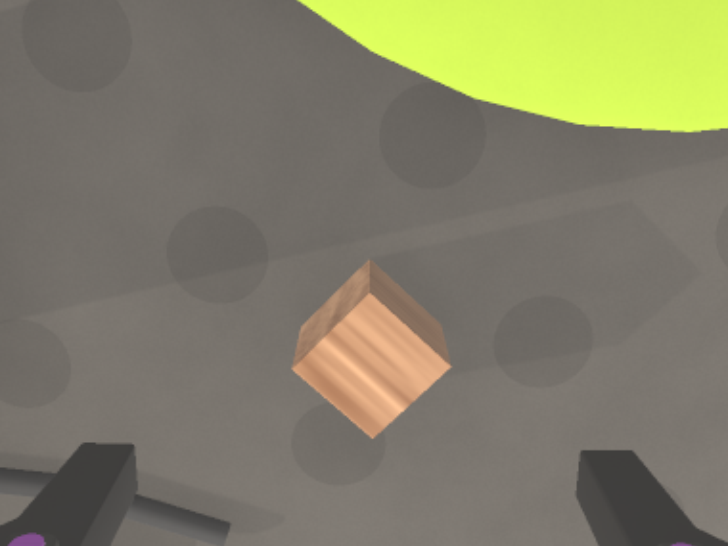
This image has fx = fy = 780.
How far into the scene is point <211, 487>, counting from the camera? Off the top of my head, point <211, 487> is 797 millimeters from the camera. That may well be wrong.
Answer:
Around 211 millimeters.
